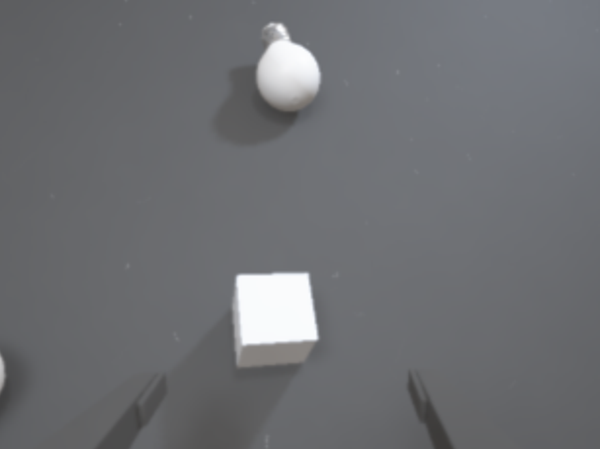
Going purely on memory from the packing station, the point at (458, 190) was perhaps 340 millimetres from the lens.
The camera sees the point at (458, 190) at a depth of 284 millimetres.
